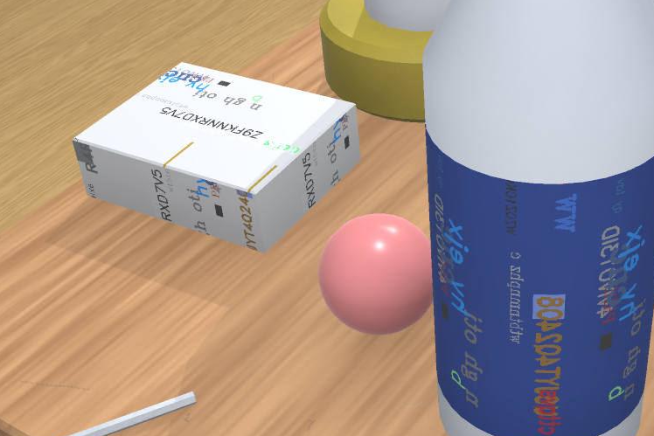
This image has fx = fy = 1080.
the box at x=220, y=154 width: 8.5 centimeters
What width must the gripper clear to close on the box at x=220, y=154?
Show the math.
Real size: about 8.5 cm (from the question)
So the width is 8.5 cm.
